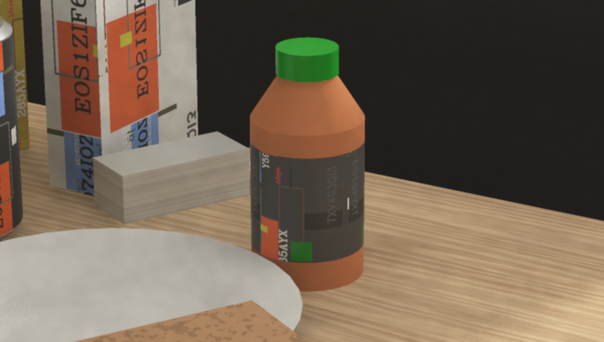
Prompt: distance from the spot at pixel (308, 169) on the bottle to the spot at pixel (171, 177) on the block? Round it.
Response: About 5 inches

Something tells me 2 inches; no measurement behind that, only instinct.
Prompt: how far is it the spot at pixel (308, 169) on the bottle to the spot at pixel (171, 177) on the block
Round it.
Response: About 5 inches

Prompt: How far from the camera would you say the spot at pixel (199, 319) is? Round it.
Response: About 32 inches

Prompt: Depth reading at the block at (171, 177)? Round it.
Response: About 41 inches

